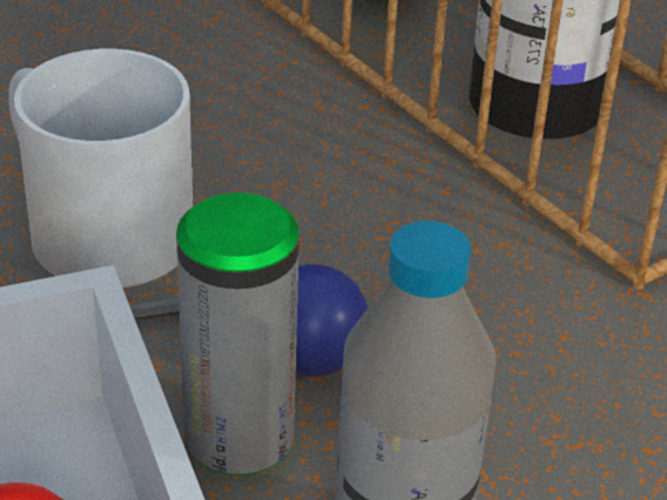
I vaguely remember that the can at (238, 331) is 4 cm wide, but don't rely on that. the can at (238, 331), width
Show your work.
Depth ≈ 66.7 cm
Edges: (181, 333), (296, 333)
Span in pixels = 296 - 181 = 115 px
Focal length ≈ 1490 px
True span = depth * span in pixels / focal length = 66.7 * 115 / 1490 = 5.1 cm
